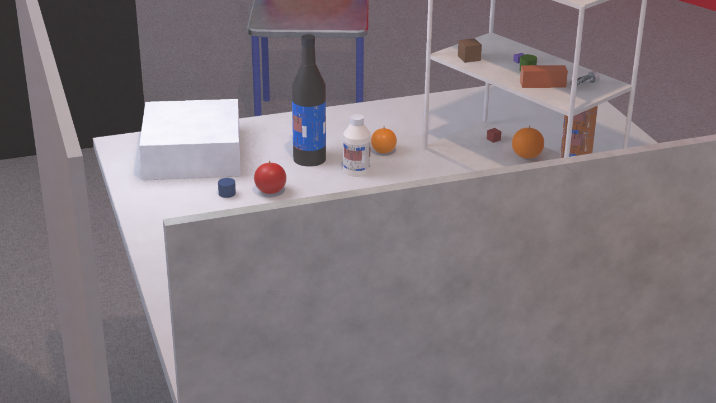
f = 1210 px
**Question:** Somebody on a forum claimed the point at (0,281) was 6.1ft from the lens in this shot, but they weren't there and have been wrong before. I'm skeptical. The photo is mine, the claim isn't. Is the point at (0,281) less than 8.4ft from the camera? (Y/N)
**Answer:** N

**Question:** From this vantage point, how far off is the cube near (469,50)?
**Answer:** It's 8.8ft away.

